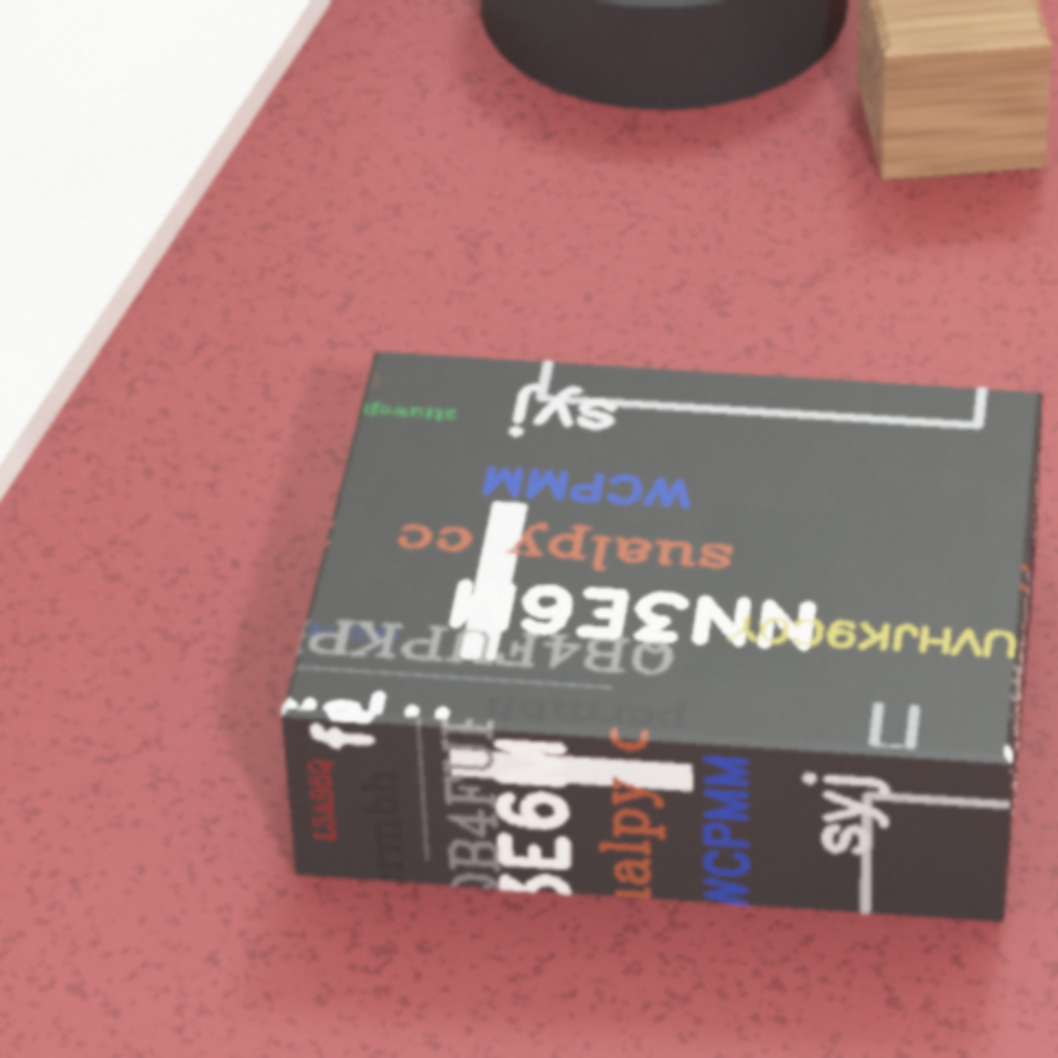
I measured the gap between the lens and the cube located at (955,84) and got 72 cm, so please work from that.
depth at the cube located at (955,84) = 72 cm.
